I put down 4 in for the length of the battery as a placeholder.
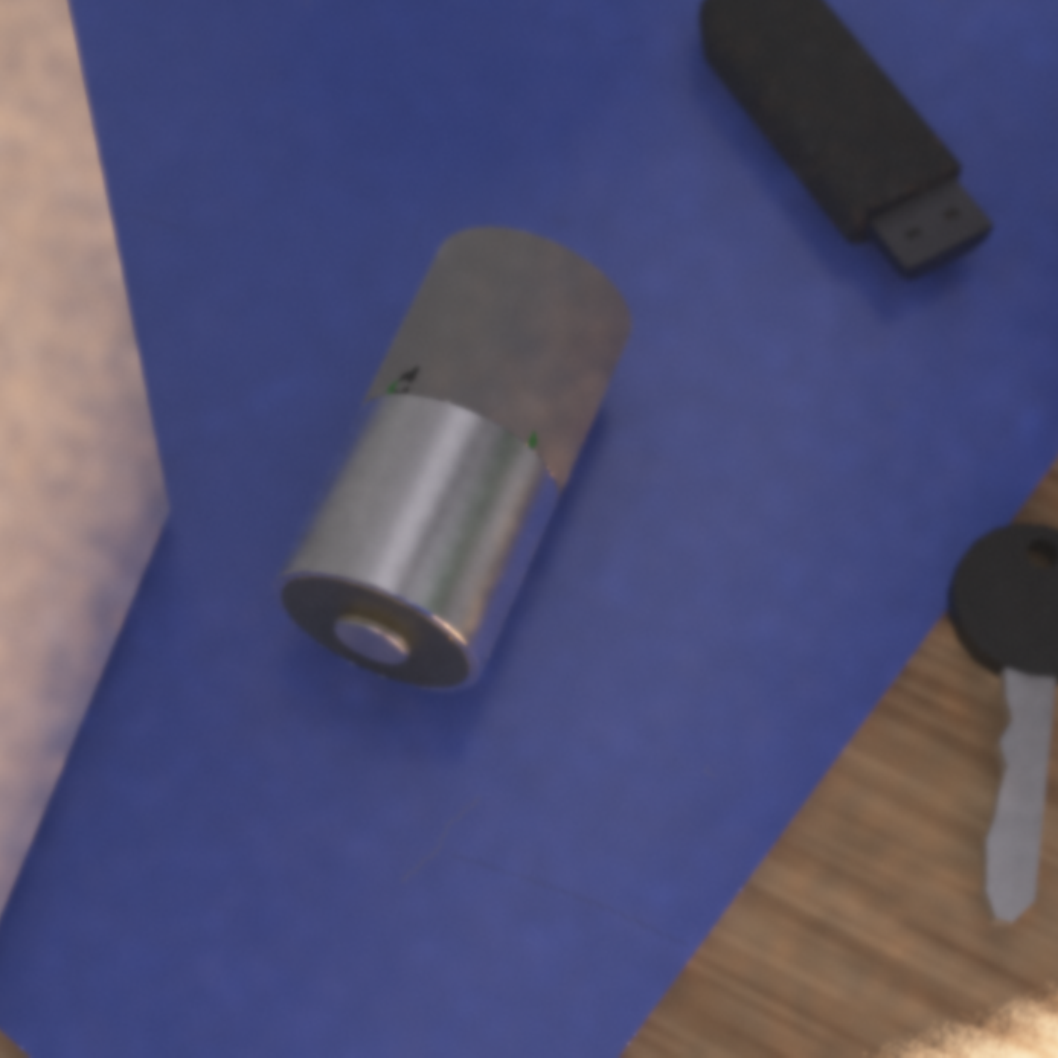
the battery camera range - 9.1 in
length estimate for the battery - 2.2 in
